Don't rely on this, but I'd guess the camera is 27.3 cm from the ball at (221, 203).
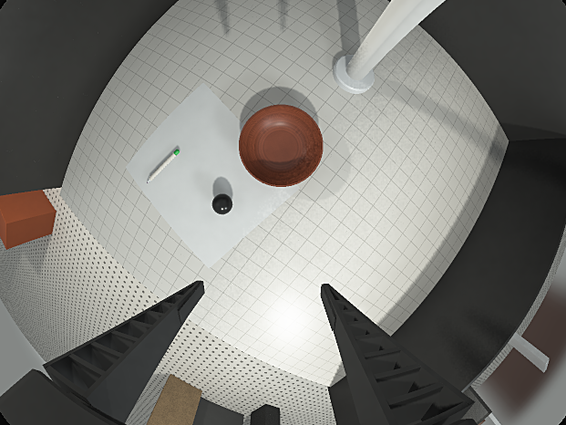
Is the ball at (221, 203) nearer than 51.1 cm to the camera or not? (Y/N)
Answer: Y
